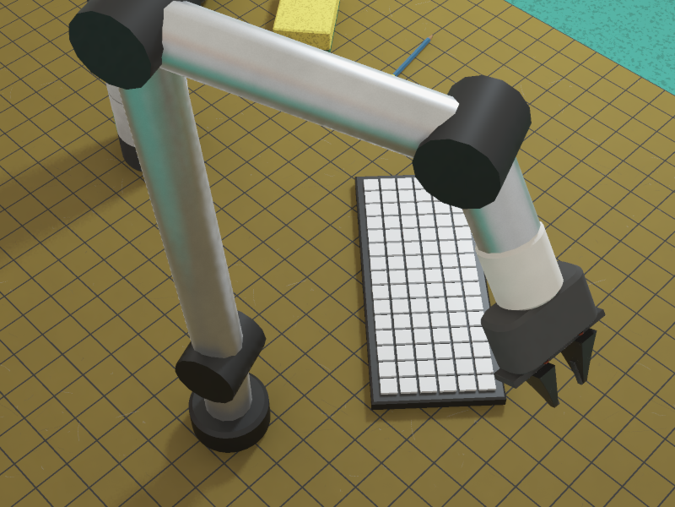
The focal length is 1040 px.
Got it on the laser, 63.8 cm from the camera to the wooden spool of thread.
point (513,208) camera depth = 65.6 cm
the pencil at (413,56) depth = 133.2 cm
